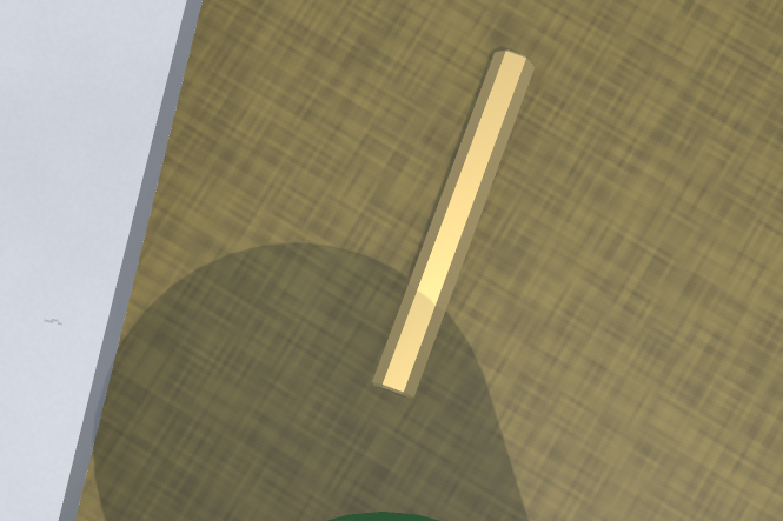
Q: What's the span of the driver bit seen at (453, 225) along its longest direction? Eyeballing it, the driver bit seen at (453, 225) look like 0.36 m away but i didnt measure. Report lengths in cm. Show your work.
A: Depth ≈ 25.9 cm
Opposite edges: (392, 391), (516, 54)
Apparent span = √((516 - 392)² + (391 - 54)²) = 359 px
Focal length ≈ 1490 px
Physical span = depth · apparent span / focal length = 25.9 · 359 / 1490 = 6.2 cm
